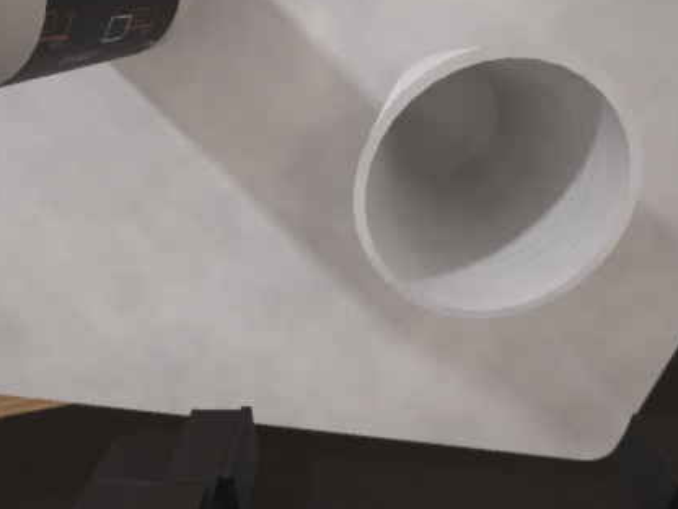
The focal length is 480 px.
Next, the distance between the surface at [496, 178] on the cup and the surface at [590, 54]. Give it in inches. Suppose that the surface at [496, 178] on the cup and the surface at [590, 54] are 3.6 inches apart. 3.6 inches.
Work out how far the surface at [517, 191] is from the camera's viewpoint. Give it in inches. 9.8 inches.
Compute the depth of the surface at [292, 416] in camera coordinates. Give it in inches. 16.8 inches.
